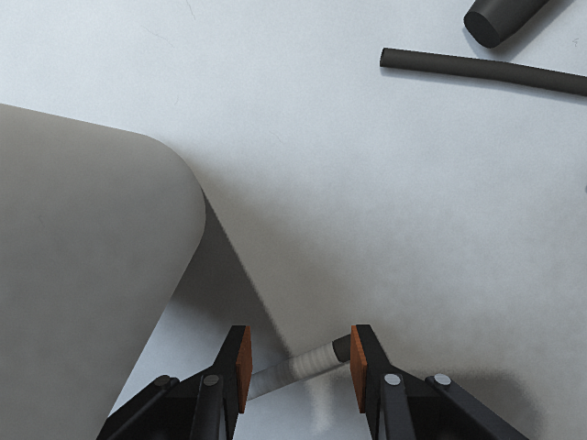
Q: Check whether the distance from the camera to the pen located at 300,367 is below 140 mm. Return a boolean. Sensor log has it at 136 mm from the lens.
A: true
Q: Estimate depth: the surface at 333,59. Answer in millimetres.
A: 111 mm
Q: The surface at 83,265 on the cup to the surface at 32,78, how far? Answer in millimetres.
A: 112 mm
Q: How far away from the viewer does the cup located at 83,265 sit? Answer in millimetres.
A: 47 mm
